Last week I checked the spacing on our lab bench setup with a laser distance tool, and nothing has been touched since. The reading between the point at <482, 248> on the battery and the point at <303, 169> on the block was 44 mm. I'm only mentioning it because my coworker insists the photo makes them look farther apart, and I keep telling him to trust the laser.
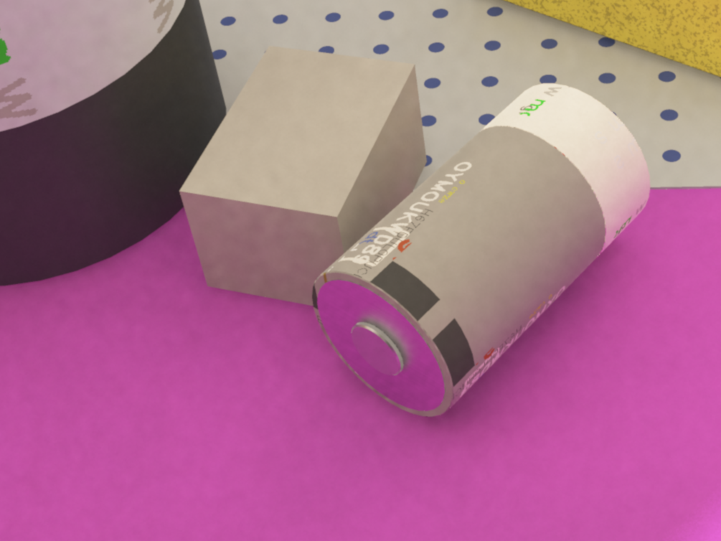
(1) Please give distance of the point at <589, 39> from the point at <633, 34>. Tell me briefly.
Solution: 13 mm
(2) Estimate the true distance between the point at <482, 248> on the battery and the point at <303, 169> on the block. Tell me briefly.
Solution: Straight line: 44 mm.
